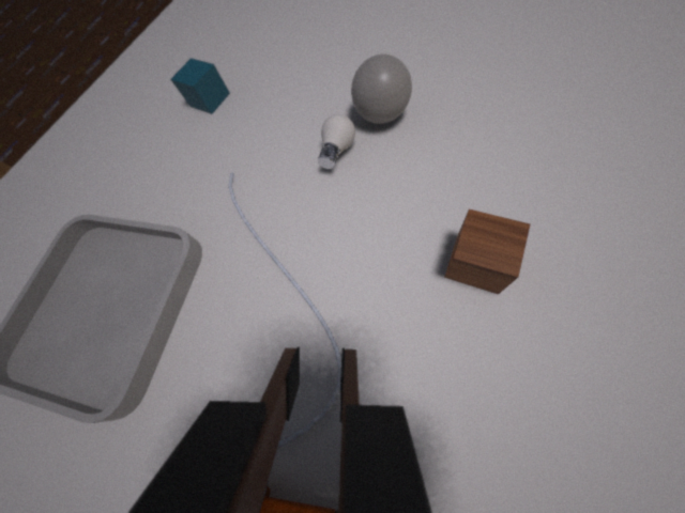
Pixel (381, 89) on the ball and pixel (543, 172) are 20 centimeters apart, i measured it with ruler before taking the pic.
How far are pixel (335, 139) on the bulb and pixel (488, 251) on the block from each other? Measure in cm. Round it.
I get 21 centimeters.
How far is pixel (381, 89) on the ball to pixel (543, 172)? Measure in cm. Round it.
It's 20 centimeters.
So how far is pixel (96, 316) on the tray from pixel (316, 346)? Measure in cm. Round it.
26 centimeters
